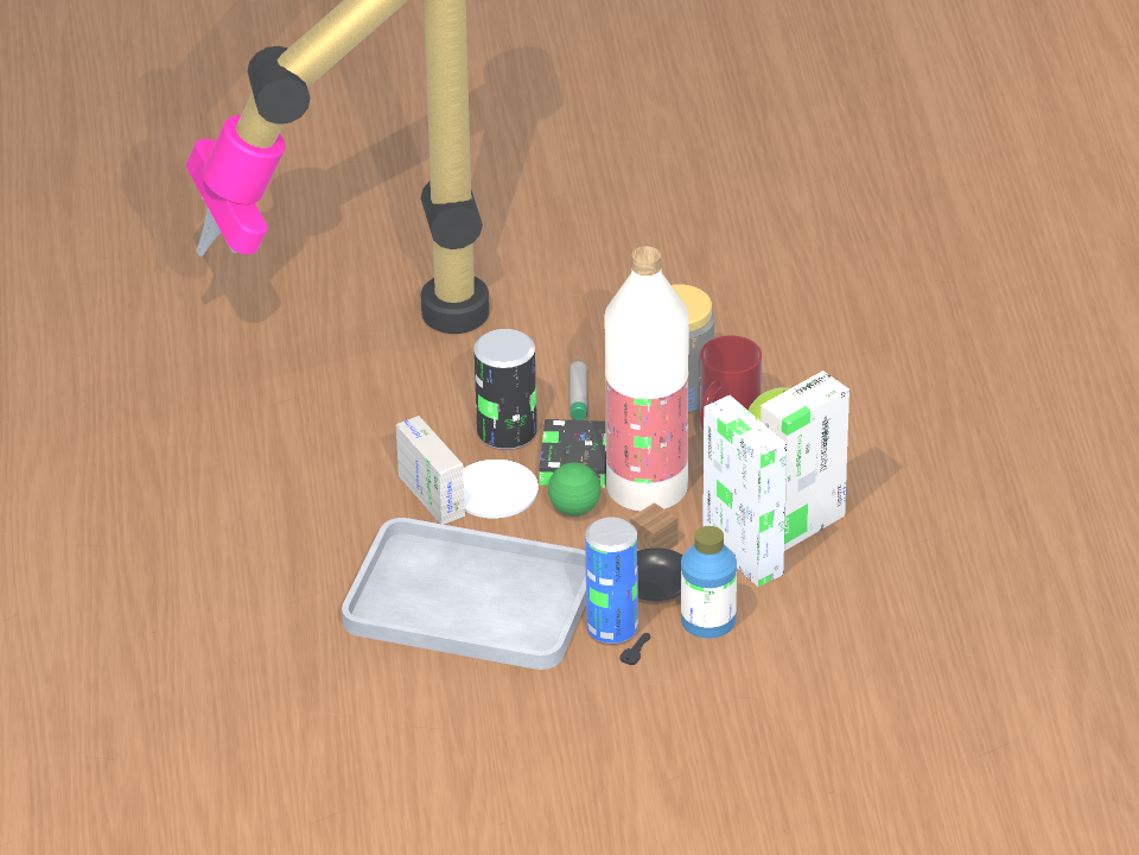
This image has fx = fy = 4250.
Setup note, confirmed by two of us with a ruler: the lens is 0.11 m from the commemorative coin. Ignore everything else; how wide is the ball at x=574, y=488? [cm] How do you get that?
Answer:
Depth ≈ 452.3 cm
Opposite edges: (548, 489), (599, 489)
Size in pixels = 599 − 548 = 51 px
True size = depth × size in pixels ÷ focal length = 452.3 × 51 ÷ 4250 = 5.4 cm
